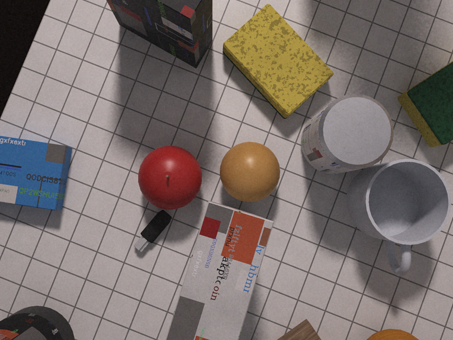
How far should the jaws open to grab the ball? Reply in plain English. The ball: about 0.06 meters.
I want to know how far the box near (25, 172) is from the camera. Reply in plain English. That's 0.6 meters.
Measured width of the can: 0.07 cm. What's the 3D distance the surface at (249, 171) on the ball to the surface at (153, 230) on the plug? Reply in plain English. 0.13 meters
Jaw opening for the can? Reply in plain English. Roughly 0.07 meters. The 0.07 cm figure must have the wrong number or unit.
